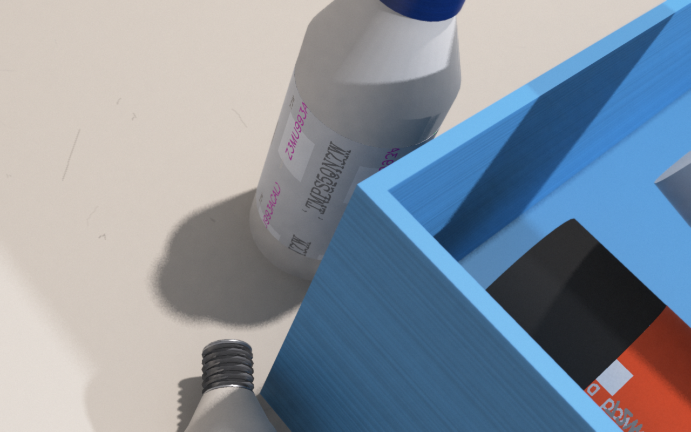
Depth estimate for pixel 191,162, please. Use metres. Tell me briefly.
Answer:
The camera is 0.333 m from pixel 191,162.
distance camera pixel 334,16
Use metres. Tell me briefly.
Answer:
Roughly 0.243 m from the viewpoint.
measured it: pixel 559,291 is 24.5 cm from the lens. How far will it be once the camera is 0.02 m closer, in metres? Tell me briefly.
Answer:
That would be 0.225 m.
